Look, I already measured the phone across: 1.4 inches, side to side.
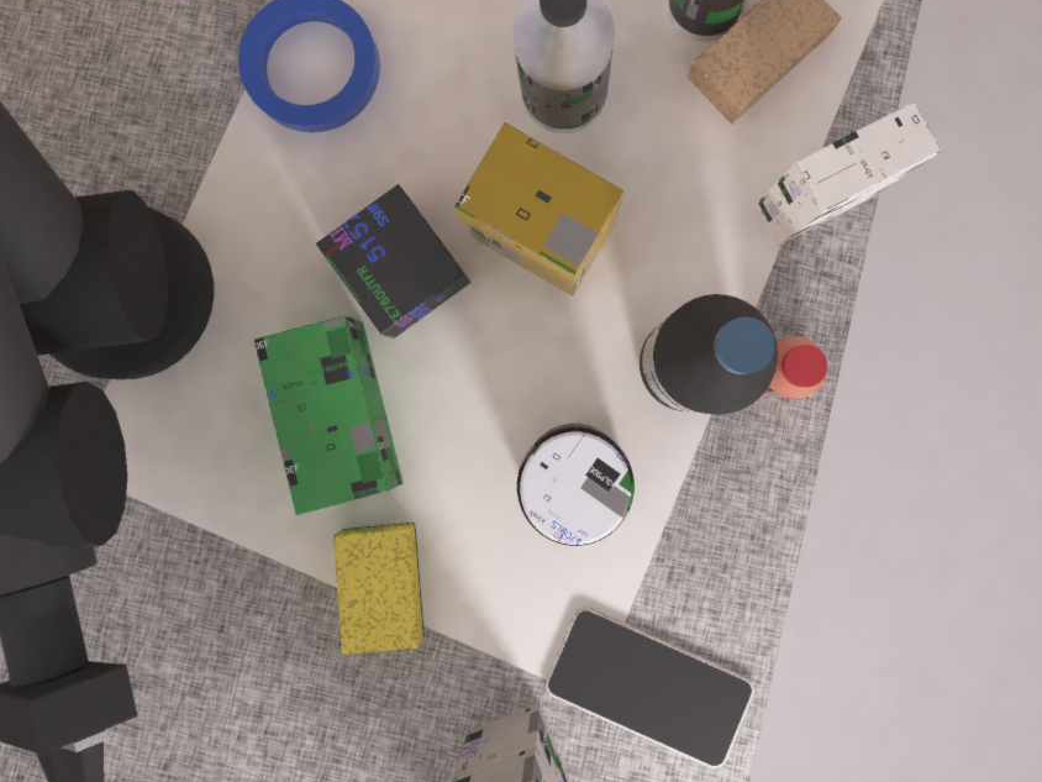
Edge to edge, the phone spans 1.4 inches.
